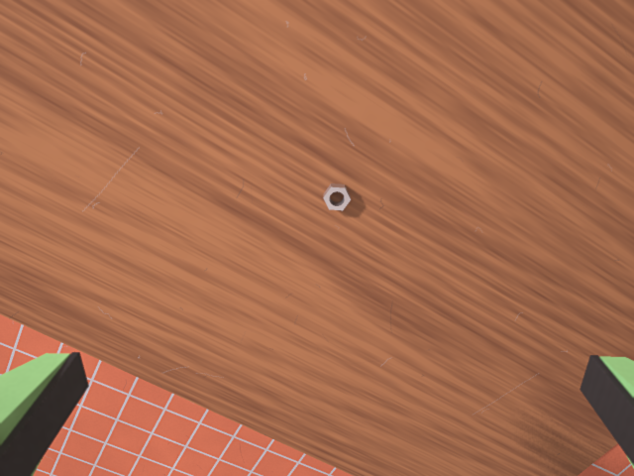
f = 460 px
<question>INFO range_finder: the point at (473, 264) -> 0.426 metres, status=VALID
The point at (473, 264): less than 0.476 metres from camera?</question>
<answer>yes</answer>
